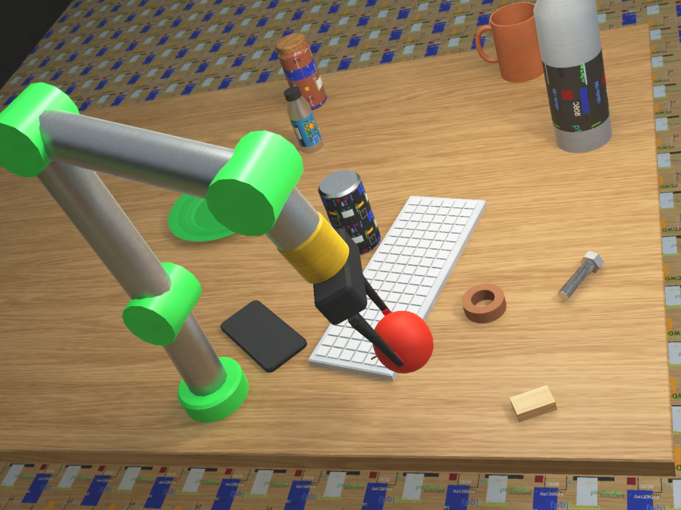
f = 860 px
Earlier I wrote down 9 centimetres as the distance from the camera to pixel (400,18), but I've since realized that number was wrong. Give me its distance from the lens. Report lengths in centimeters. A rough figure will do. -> 344
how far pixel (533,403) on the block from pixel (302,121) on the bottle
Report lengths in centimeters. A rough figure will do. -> 75
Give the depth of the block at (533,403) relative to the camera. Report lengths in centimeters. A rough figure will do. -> 101
